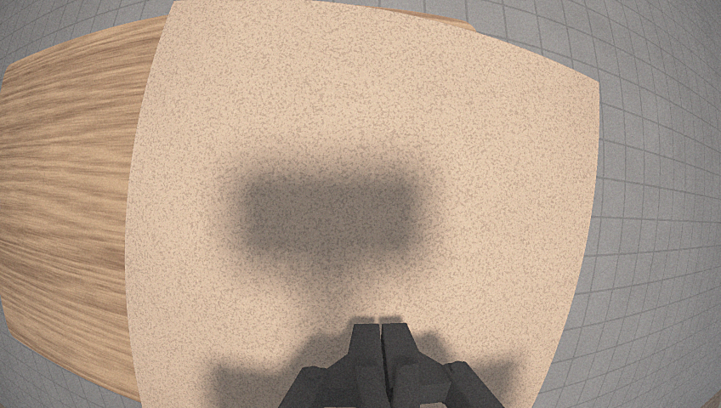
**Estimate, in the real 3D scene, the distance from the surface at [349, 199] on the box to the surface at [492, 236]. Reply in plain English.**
Close to 5.6 cm.

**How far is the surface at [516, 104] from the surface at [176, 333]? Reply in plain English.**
My estimate is 16.9 cm.

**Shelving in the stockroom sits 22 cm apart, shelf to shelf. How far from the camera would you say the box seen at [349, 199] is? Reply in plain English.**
It's about 10.8 cm away.

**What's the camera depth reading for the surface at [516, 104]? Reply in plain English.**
Roughly 10.8 cm.

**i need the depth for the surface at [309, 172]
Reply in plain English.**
Roughly 10.6 cm from the viewpoint.

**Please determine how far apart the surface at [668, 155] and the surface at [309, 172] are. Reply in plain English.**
Just about 24.1 cm.

